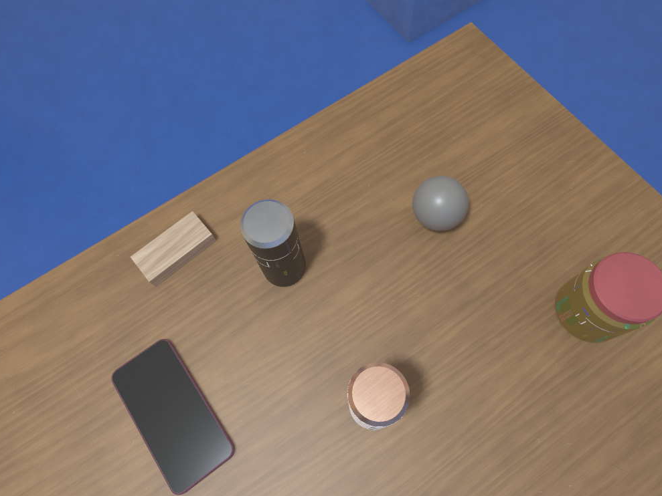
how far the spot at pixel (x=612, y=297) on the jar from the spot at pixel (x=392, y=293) 22.8cm
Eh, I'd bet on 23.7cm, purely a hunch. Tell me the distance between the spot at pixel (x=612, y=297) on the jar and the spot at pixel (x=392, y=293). 22.8cm
